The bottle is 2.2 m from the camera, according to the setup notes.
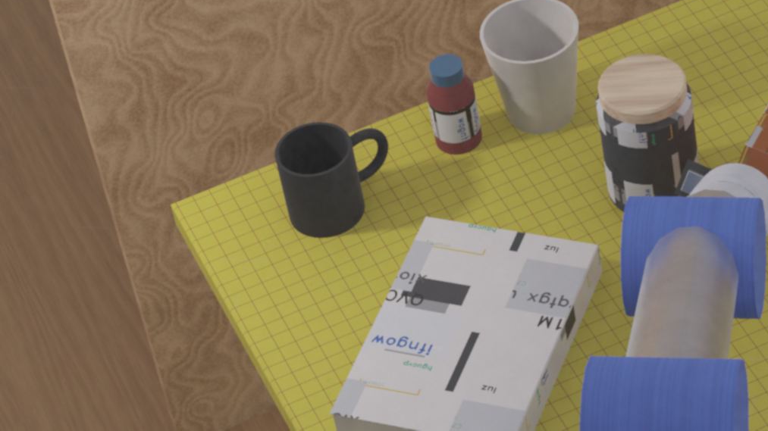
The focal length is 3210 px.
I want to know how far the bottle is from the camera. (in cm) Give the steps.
Distance = 220.0 cm (from the question)
So the depth is 220.0 cm.
